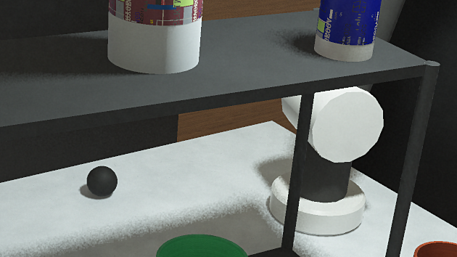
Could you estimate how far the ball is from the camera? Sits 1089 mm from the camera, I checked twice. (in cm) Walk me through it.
Depth: about 108.9 cm (given)
Answer: 108.9 cm
